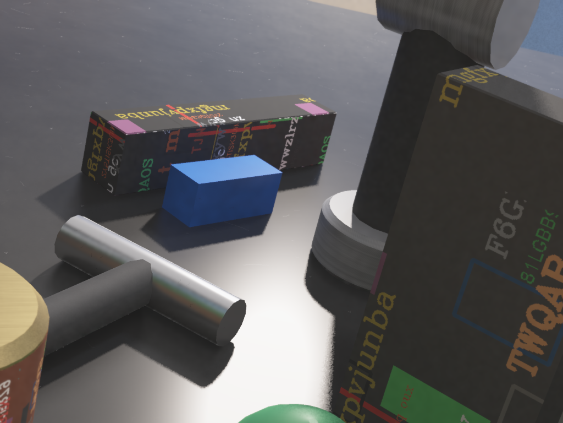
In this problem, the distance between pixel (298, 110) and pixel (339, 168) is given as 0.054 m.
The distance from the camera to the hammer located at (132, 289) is 0.437 m.
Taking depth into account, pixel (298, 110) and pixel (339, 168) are 0.054 m apart.
